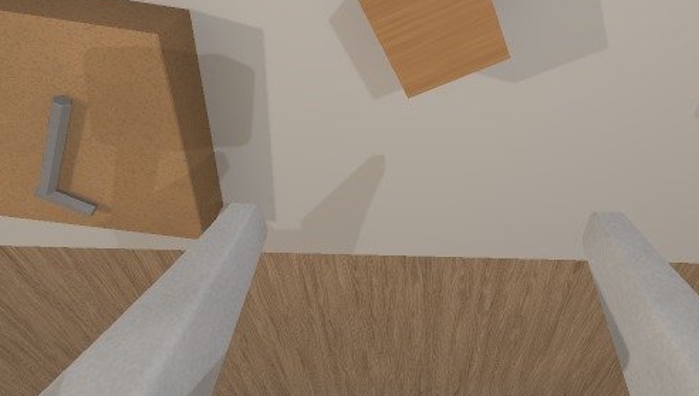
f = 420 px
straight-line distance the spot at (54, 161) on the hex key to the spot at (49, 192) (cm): 2.9
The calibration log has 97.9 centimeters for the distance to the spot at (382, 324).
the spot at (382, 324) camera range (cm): 97.9
